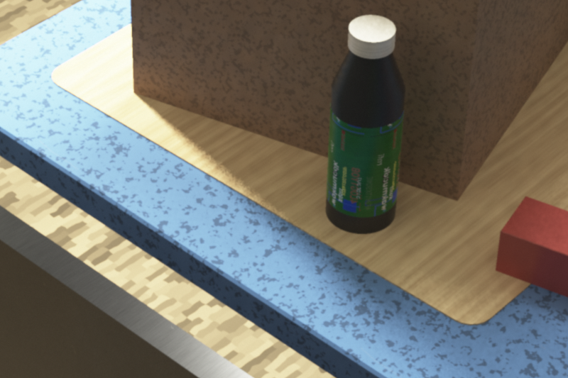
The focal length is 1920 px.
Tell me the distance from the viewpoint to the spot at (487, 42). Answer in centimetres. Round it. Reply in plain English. It's 127 cm away.
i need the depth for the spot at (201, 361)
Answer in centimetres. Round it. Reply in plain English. 103 cm.
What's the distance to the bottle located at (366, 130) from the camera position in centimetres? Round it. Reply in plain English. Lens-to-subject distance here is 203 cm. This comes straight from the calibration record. From what you told me, 203 cm.
